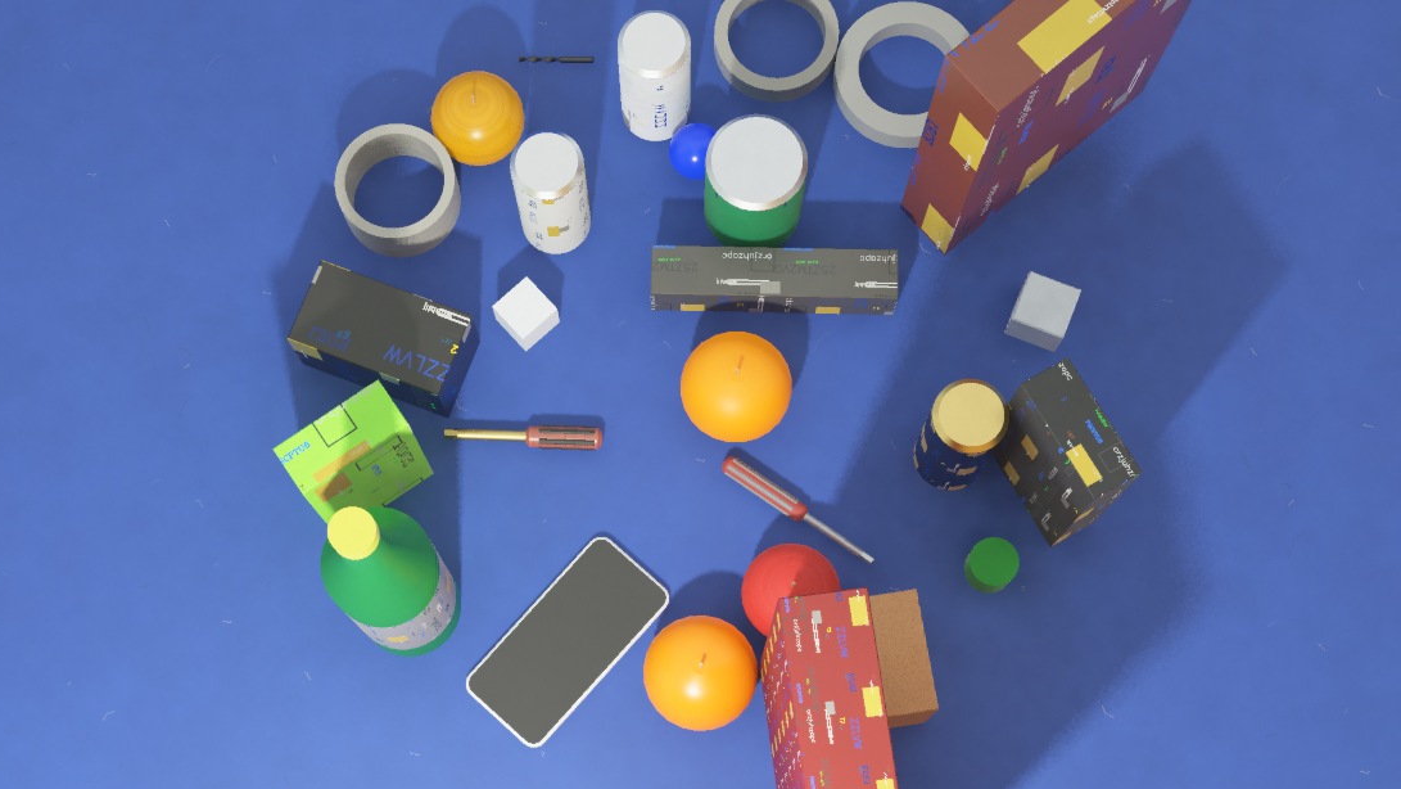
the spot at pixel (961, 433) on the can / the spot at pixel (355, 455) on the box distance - 42 cm
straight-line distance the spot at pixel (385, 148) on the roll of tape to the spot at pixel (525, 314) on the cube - 18 cm
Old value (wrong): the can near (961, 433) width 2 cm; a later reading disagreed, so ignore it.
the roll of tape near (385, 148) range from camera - 170 cm
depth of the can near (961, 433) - 151 cm
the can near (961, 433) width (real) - 5 cm
